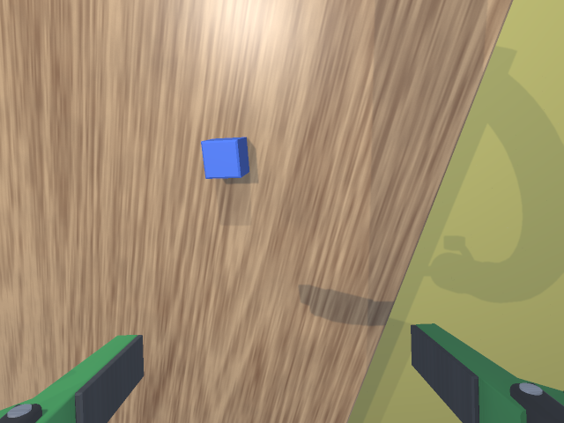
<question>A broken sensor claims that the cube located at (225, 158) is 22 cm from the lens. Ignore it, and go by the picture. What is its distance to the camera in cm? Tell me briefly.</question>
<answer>Looks like 26.2 cm.</answer>
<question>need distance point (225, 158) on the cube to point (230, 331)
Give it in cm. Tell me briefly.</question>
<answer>roughly 19.8 cm</answer>
